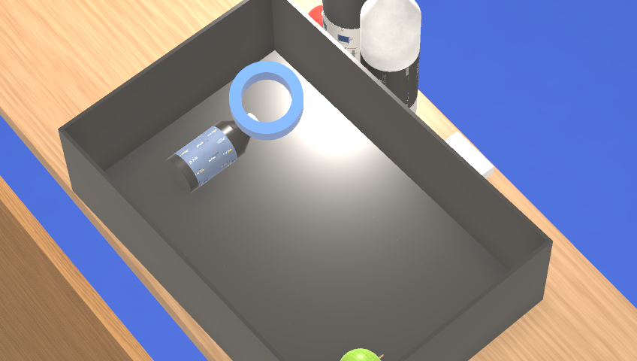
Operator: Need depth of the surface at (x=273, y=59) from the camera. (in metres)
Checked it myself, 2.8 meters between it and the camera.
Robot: 2.8
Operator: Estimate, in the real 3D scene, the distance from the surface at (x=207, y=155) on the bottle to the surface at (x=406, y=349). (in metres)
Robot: 0.39
